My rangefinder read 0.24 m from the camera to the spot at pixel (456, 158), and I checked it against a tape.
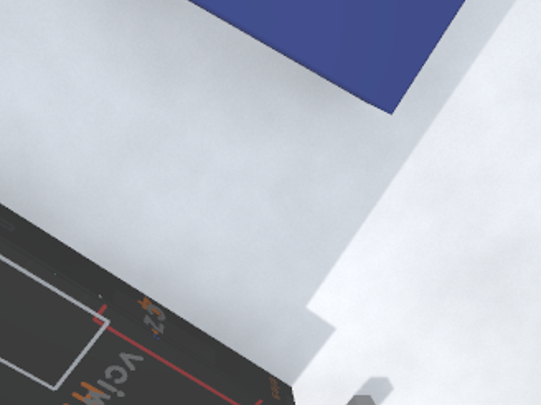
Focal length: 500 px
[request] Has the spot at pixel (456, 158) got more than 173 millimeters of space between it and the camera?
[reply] yes
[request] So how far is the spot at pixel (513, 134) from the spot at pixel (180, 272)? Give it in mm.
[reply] It comes to 168 millimeters.
